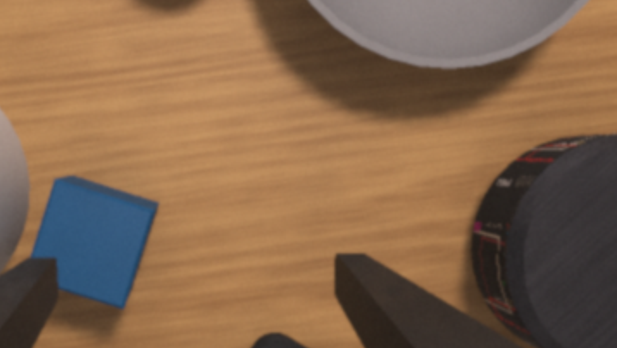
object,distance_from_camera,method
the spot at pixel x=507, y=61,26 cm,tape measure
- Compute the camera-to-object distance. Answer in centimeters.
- 26 cm
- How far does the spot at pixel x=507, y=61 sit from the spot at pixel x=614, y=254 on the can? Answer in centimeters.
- Approximately 7.9 cm
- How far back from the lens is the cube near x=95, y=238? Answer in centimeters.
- Approximately 19.9 cm
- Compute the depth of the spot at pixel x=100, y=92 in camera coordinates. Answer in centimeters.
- Approximately 23.1 cm
